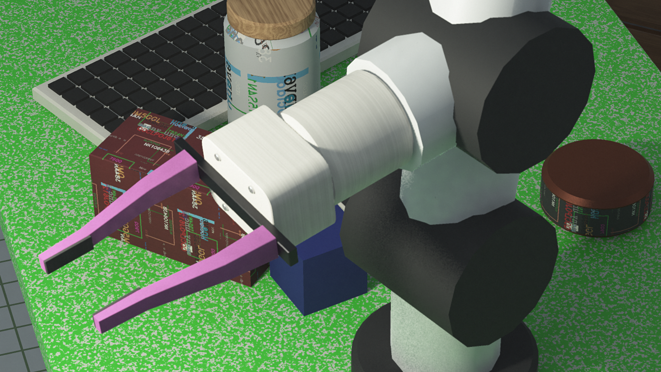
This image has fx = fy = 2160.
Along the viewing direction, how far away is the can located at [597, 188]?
1.61m

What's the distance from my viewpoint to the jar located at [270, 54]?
1.63m

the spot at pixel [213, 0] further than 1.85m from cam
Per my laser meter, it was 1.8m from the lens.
no

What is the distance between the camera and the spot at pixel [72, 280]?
1.52m

